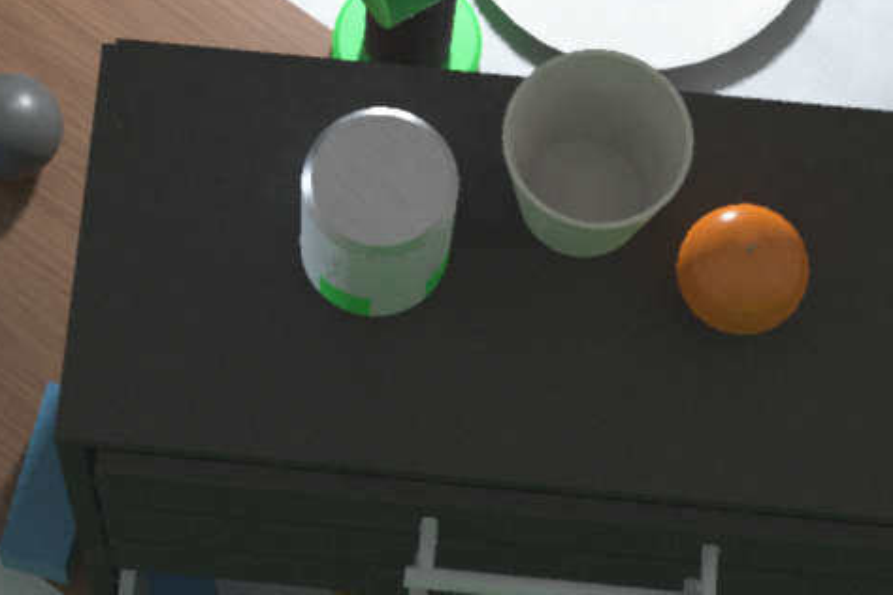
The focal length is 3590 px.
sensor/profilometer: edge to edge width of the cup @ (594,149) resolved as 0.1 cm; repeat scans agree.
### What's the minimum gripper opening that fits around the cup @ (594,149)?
It looks closer to 0.1 metres, so I'd double-check that 0.1 cm.

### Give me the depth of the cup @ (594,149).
1.81 metres

